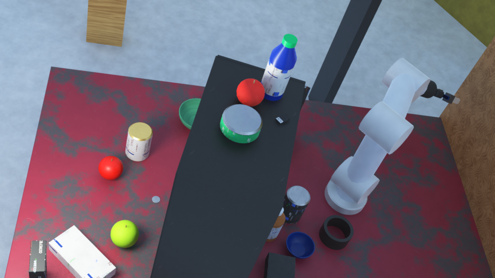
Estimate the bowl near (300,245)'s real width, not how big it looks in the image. 0.09 m
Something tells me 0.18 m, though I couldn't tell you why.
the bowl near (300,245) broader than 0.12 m nope
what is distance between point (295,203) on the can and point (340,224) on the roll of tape 0.19 m
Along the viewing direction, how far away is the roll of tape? 1.98 m
